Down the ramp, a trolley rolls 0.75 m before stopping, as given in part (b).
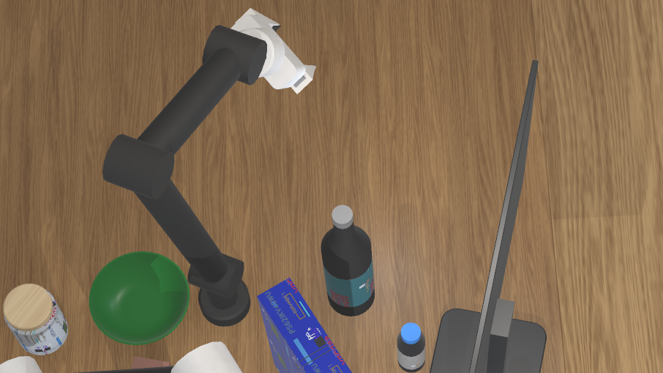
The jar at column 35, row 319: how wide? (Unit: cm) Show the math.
Depth: about 247.7 cm
Opposite edges: (13, 333), (56, 304)
Size in pixels = sqrt((56 - 13)^2 + (333 - 304)^2) = 52 px
Focal length: about 1610 px
True size = depth * size in pixels / focal length = 247.7 * 52 / 1610 = 8.0 cm
